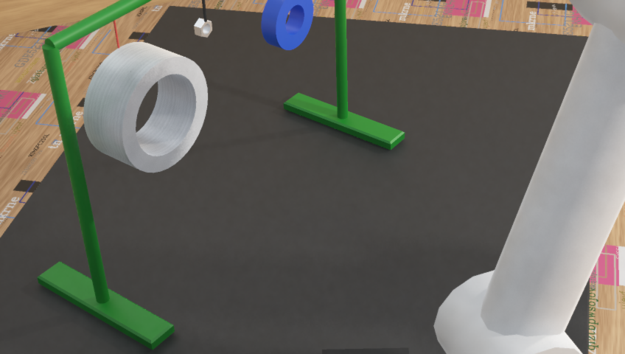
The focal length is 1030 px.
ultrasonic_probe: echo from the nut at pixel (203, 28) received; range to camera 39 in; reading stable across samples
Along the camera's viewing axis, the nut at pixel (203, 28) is 39 in out.
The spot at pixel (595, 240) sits 28.1 in from the camera.
